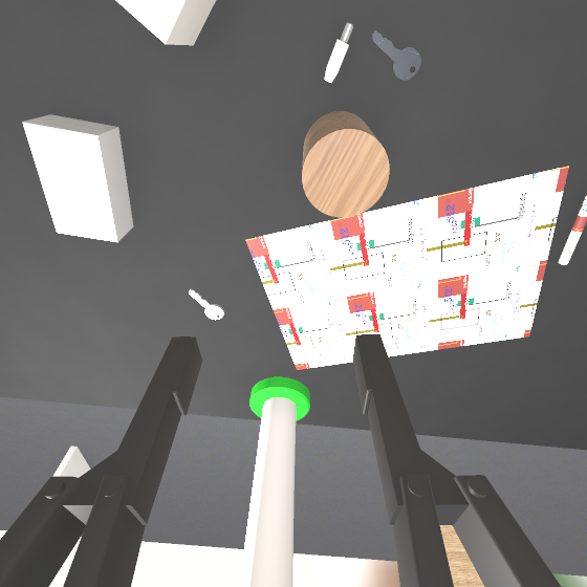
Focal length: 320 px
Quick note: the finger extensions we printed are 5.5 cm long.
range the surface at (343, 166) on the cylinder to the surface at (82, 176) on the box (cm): 21.2
